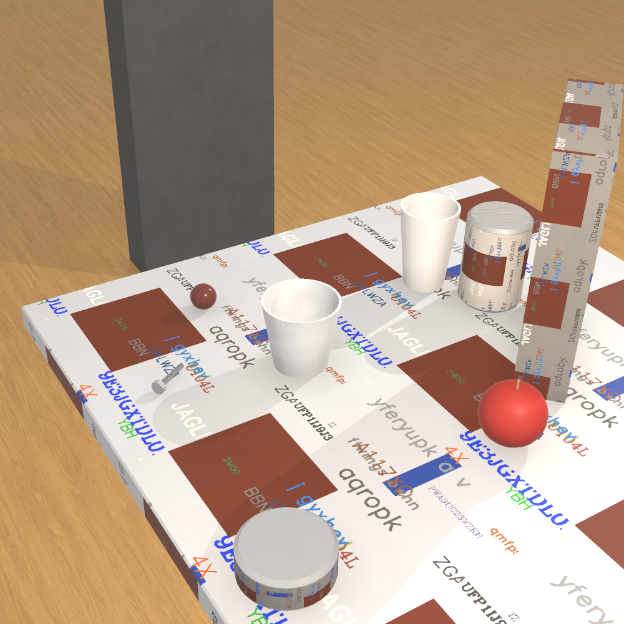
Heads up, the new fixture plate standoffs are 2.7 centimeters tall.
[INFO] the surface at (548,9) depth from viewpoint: 466 centimeters
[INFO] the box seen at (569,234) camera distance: 87.3 centimeters
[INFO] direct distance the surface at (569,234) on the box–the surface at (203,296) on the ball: 41.9 centimeters
